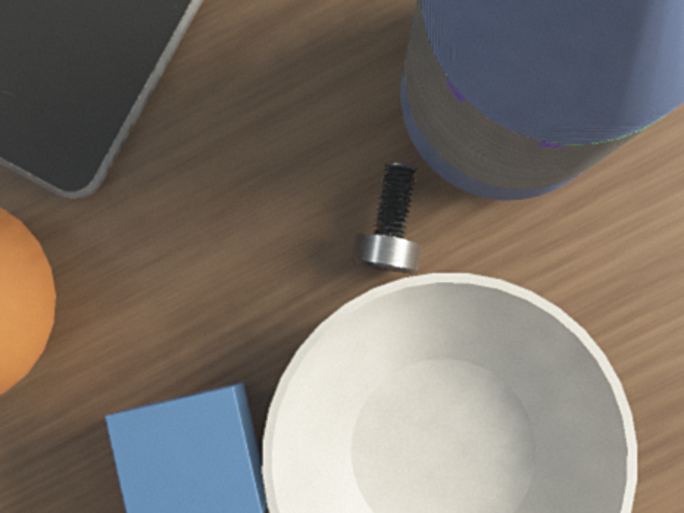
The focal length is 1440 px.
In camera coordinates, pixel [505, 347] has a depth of 49.1 centimetres.
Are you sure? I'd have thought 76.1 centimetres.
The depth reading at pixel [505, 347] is 49.1 centimetres.
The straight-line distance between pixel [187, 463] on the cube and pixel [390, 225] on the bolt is 10.5 centimetres.
